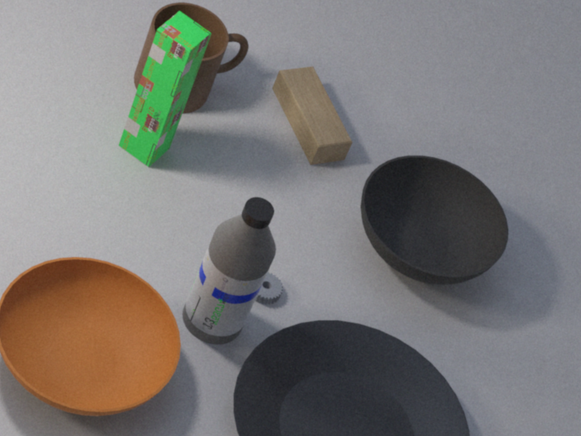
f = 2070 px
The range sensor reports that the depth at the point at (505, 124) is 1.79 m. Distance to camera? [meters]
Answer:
1.79 m
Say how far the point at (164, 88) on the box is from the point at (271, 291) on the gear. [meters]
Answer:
0.18 m
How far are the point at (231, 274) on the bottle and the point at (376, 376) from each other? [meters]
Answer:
0.16 m
